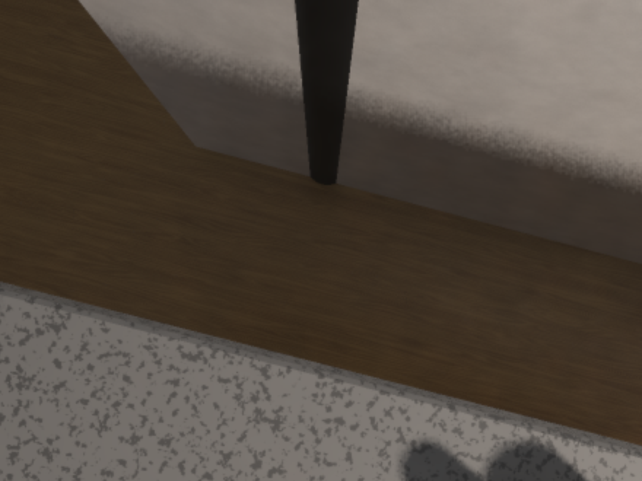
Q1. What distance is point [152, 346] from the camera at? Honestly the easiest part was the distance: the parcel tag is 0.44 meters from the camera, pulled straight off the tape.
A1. about 0.225 meters

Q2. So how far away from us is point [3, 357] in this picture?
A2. about 0.225 meters

